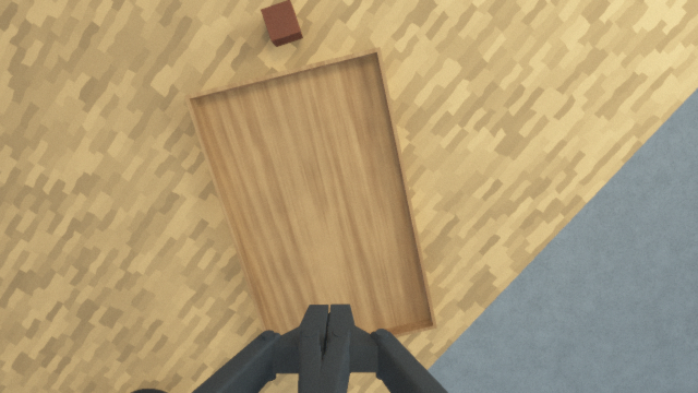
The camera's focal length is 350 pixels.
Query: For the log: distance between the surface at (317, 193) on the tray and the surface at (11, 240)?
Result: about 328 millimeters
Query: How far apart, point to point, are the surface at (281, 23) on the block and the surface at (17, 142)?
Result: about 290 millimeters
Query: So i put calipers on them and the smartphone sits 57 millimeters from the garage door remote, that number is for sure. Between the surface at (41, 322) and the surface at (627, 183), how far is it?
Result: about 1388 millimeters
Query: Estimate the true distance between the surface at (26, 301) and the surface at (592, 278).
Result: about 1383 millimeters
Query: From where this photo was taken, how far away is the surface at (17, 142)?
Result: about 349 millimeters
